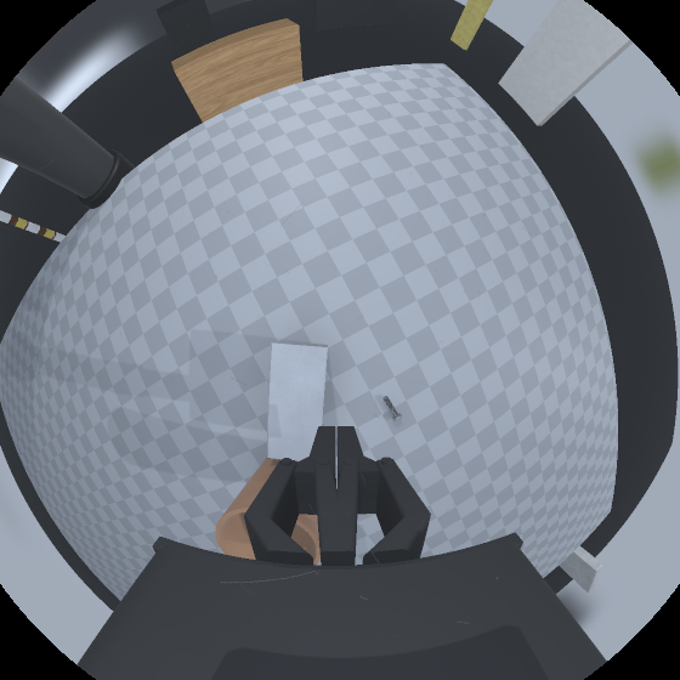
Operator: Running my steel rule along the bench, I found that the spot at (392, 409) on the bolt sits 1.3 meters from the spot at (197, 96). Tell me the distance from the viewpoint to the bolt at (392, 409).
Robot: 0.219 meters
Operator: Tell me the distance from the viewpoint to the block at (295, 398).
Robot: 0.164 meters
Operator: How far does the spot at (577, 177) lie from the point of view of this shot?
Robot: 1.199 meters
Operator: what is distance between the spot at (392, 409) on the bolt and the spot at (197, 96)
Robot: 1.3 meters
